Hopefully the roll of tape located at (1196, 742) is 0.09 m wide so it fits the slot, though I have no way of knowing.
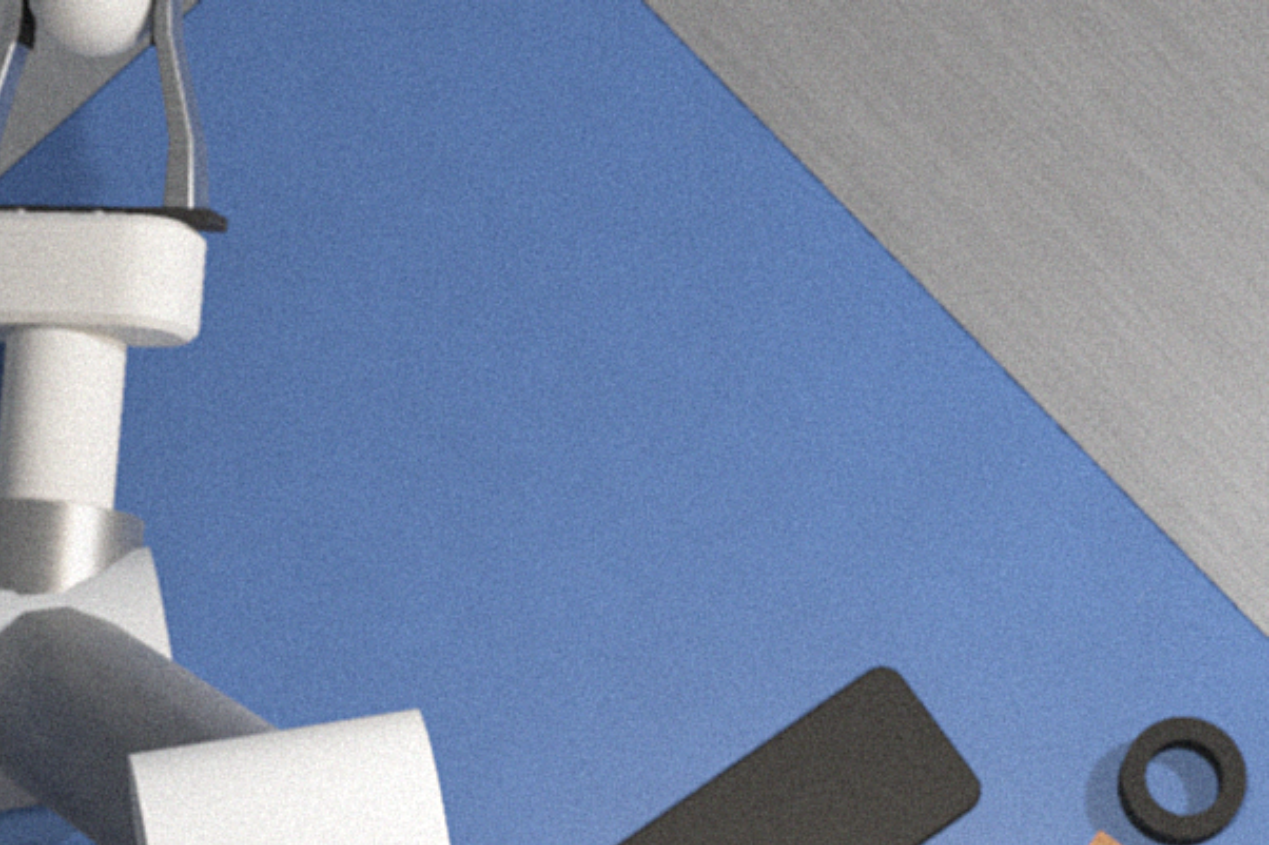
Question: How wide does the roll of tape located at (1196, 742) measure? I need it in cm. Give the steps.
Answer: Distance ~ 339.8 cm
Endpoints: (1126, 754), (1235, 808)
Size in pixels = sqrt((1235 - 1126)**2 + (808 - 754)**2) = 122 px
Focal length ~ 8280 px
Actual size = distance * size in pixels / focal length = 339.8 * 122 / 8280 = 5.0 cm
